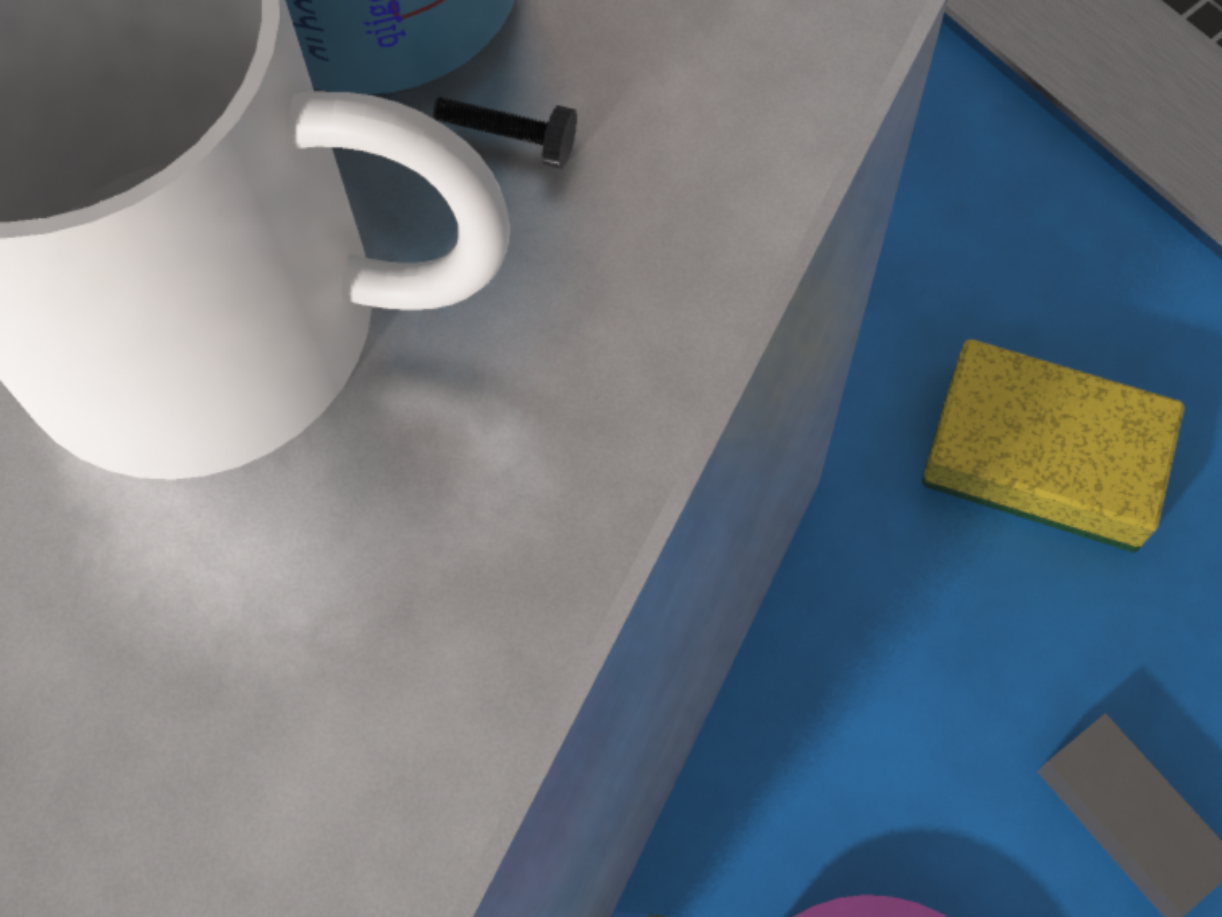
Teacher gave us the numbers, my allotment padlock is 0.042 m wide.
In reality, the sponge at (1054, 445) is 0.067 m wide.
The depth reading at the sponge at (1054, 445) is 0.666 m.
